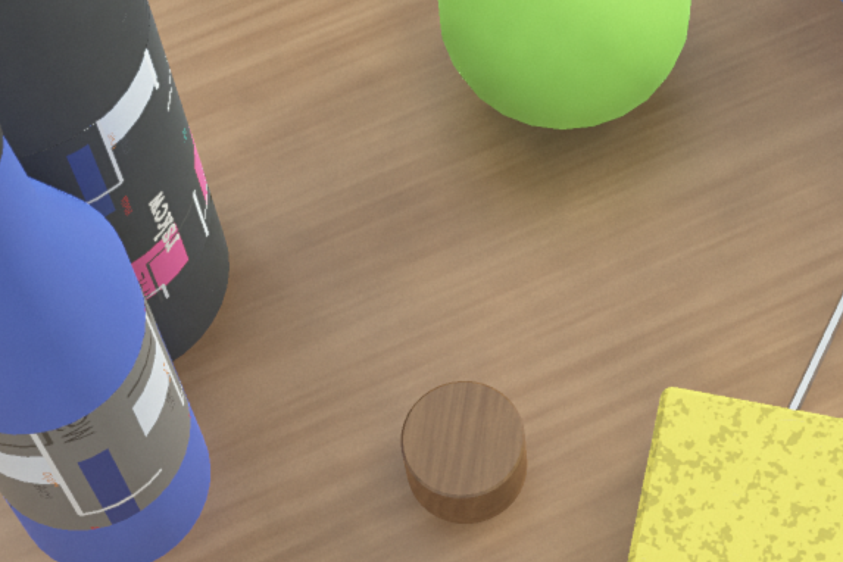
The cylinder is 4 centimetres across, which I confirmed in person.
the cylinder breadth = 4 centimetres
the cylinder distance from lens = 76 centimetres
